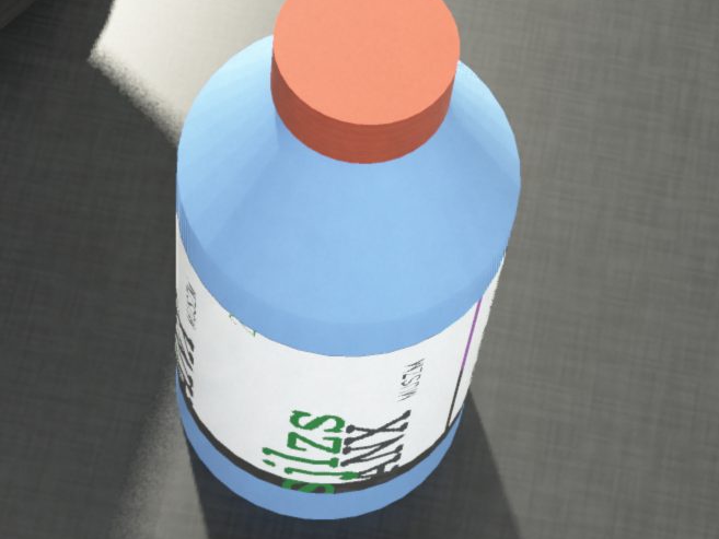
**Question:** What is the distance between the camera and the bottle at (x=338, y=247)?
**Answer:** 41.1 centimetres.

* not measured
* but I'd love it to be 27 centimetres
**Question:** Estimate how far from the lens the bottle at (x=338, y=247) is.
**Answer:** 41.1 centimetres.

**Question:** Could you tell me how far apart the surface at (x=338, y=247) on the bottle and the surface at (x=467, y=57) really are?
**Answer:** 15.4 centimetres.

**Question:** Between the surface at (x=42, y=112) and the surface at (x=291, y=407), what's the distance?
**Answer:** 12.1 centimetres.

